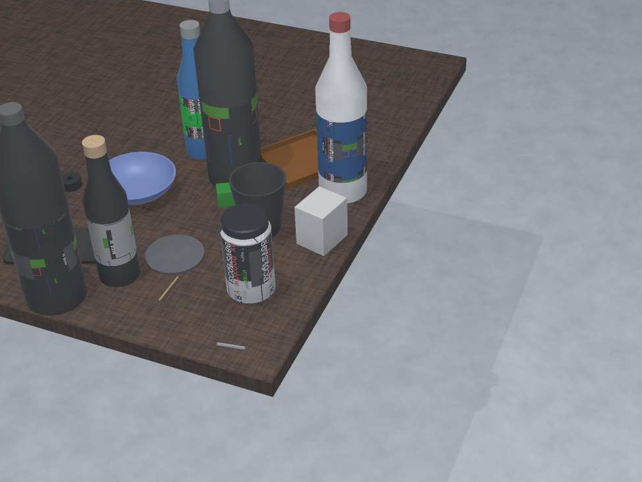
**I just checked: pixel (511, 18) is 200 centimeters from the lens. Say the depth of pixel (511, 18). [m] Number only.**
2

